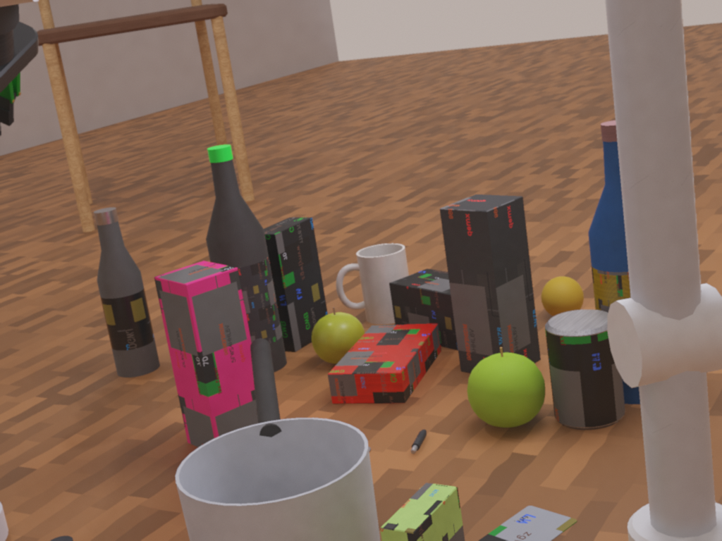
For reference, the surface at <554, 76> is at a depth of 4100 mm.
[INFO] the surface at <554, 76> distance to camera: 4100 mm.
